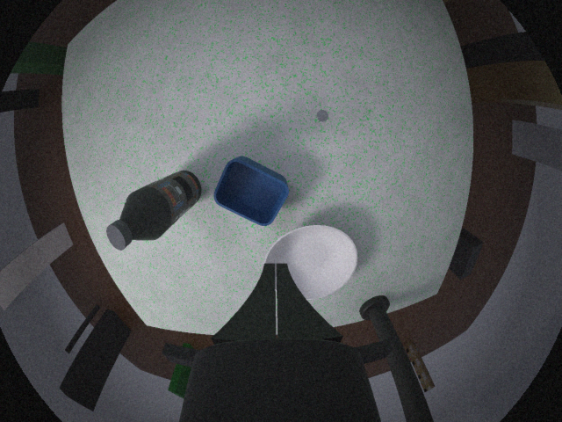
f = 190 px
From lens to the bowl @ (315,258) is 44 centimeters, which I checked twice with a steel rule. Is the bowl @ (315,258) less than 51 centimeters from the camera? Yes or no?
yes
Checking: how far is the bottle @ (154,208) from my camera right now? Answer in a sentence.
It's 22 centimeters away.
